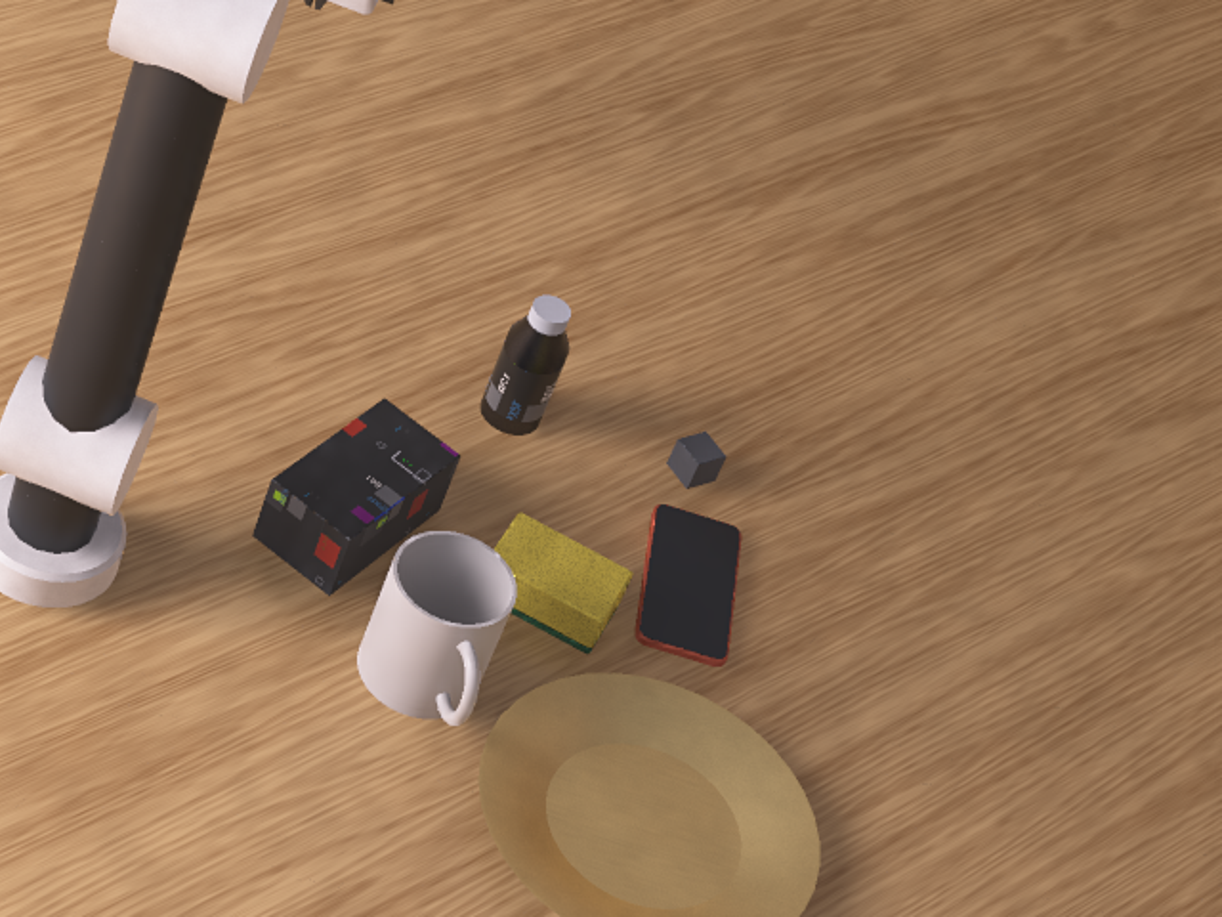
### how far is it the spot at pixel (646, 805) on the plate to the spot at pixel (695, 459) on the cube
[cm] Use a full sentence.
The 3D distance between the spot at pixel (646, 805) on the plate and the spot at pixel (695, 459) on the cube comes to 33 cm.

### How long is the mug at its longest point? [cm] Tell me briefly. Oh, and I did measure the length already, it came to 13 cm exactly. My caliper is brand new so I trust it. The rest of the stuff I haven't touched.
Along its longest axis, the mug measures 13 cm.

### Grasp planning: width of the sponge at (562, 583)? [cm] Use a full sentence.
The width across the sponge at (562, 583) works out to 9 cm.

